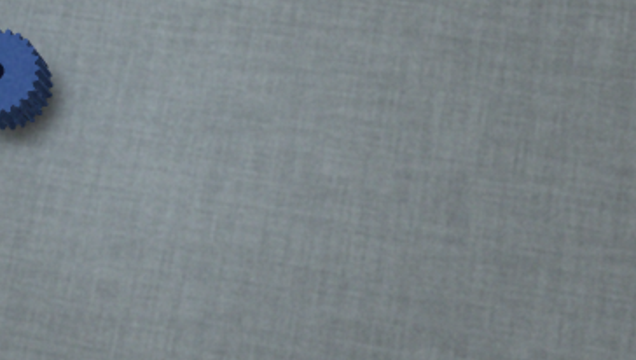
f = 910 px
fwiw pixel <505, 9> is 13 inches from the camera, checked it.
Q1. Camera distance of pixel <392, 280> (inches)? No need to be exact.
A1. 12 inches

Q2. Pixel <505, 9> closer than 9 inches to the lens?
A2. No

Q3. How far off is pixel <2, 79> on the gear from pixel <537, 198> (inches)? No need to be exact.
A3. 7 inches

